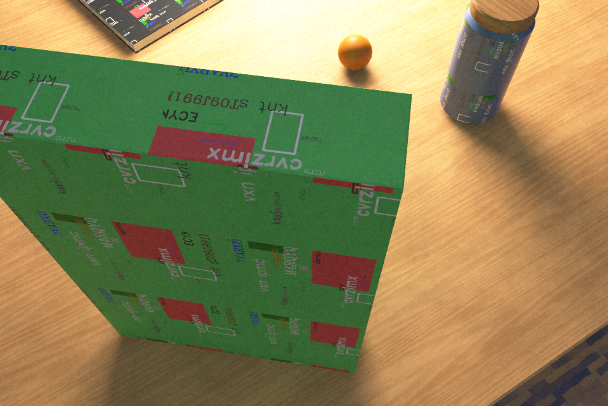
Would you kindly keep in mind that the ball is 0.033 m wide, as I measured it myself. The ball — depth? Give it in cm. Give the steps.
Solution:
Real span ≈ 3.3 cm (from the question)
Edges: (342, 64), (367, 39)
Span in pixels = sqrt((367 - 342)^2 + (64 - 39)^2) = 35 px
Focal length ≈ 590 px
Distance from the camera = focal length * real span / span in pixels = 590 * 3.3 / 35 = 55.6 cm
